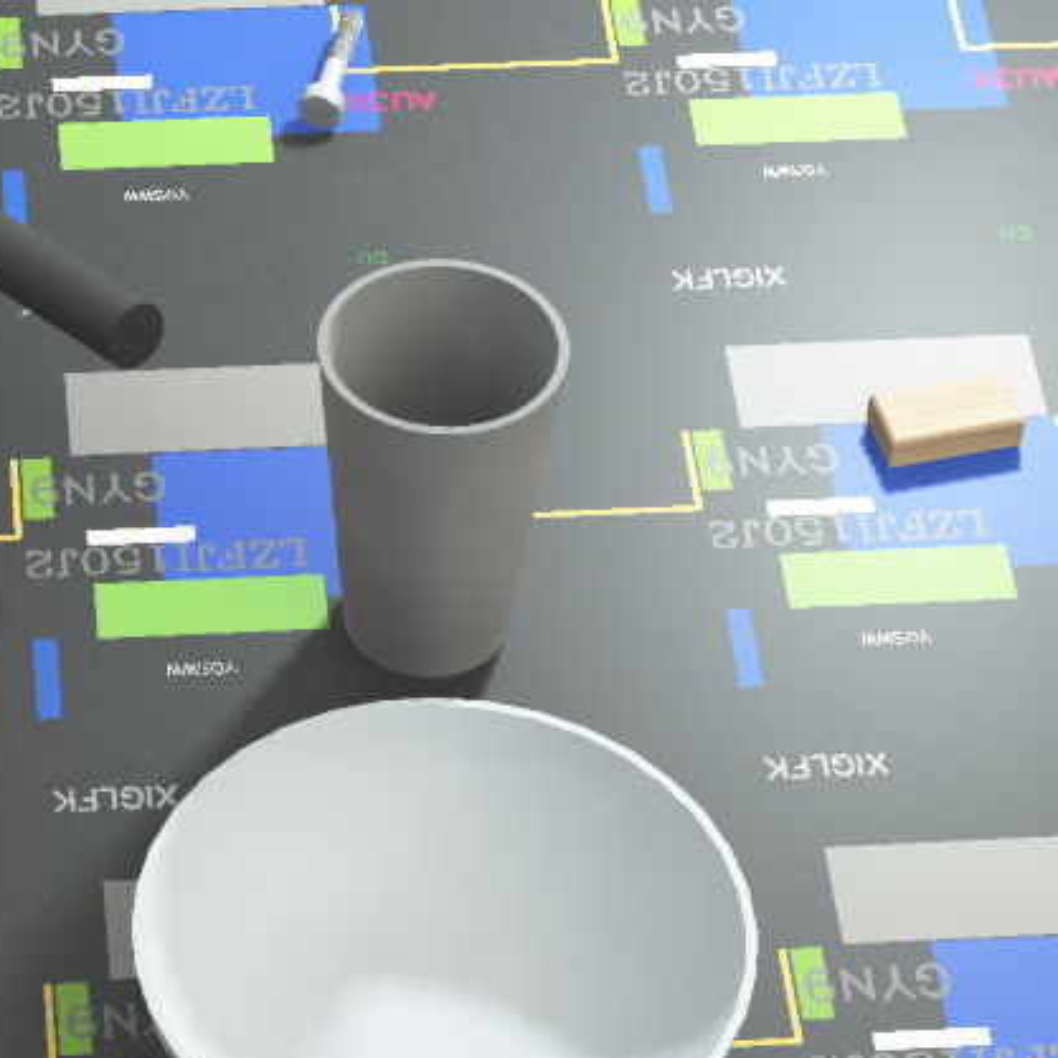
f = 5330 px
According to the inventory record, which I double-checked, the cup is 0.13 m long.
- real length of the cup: 0.13 m.
